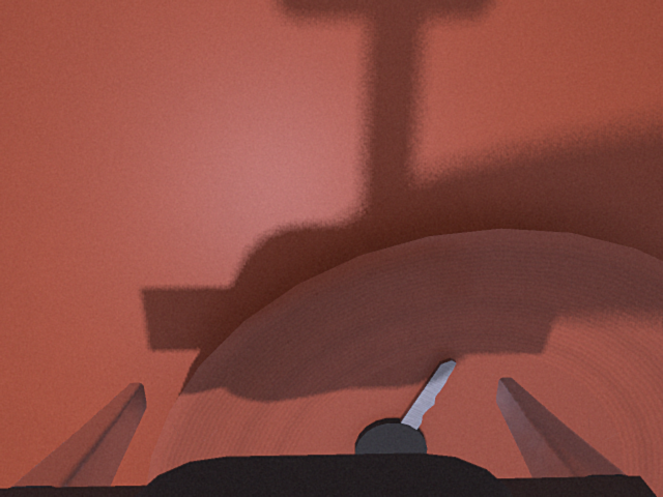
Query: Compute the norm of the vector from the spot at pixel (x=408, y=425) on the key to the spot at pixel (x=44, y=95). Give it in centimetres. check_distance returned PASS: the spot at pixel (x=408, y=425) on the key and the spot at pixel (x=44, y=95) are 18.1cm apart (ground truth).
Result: Straight line: 18.1cm.
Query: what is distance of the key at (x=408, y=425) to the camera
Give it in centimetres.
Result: 18.7cm.
